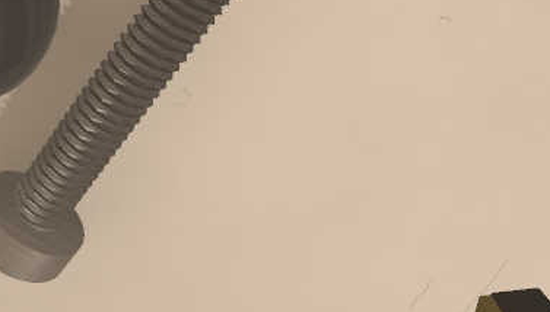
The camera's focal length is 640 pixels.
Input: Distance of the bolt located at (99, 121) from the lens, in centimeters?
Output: approx. 17.8 centimetres
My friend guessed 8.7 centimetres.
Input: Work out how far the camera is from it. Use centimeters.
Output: approx. 17.8 centimetres
